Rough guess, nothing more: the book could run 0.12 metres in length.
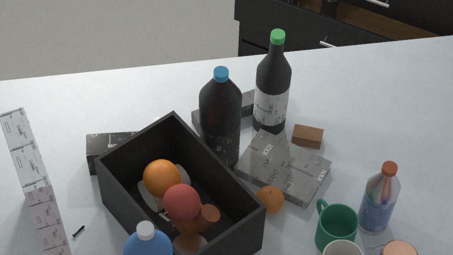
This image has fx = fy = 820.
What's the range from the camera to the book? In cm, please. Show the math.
True span: about 18.4 cm
Edge pixels: (245, 150), (319, 186)
Span in pixels = sqrt((319 - 245)^2 + (186 - 150)^2) = 82 px
Distance from the camera = focal length * true span / span in pixels = 820 * 18.4 / 82 = 184.0 cm
